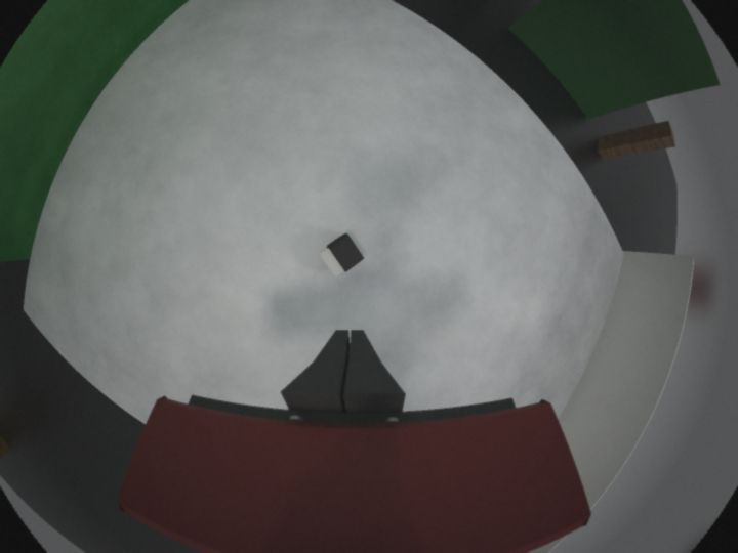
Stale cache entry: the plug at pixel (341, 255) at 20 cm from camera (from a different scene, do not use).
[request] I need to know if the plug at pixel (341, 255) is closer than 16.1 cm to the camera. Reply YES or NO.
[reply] NO
